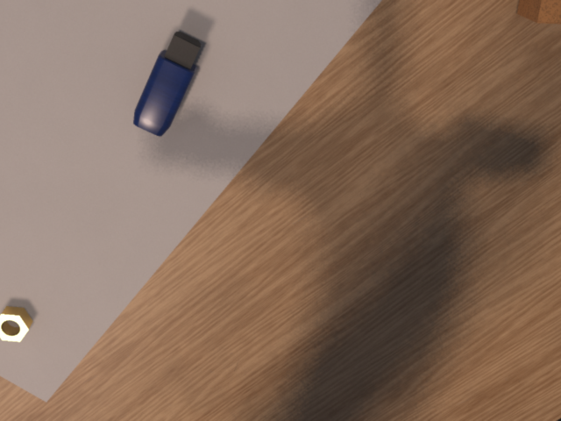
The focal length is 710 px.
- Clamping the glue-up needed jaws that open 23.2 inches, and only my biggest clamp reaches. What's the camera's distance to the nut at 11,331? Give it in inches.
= 15
